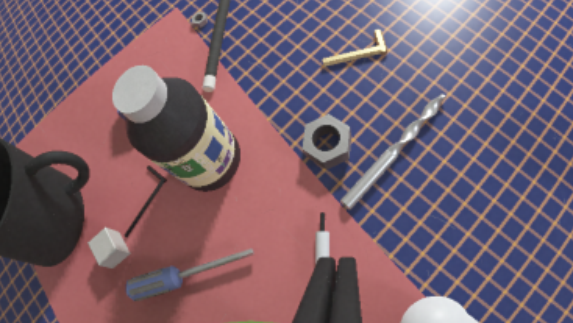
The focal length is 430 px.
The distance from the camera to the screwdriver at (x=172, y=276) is 0.295 metres.
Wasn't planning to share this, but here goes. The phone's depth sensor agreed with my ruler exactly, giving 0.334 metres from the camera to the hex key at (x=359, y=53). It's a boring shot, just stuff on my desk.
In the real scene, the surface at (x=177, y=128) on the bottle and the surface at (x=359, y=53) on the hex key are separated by 0.164 metres, point to point.
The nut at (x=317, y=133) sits 0.317 metres from the camera.
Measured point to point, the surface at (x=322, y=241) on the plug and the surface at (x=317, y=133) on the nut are 0.08 metres apart.
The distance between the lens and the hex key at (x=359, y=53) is 0.334 metres.
